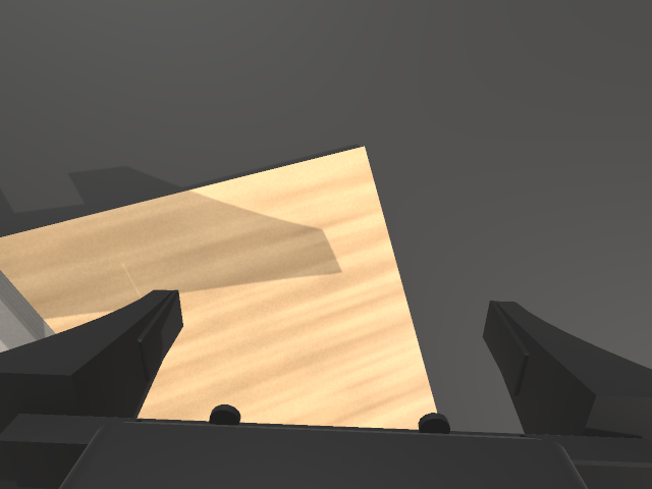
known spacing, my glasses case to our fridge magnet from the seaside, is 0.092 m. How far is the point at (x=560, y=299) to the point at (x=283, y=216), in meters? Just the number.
0.116

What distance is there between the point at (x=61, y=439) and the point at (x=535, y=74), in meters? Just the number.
0.186

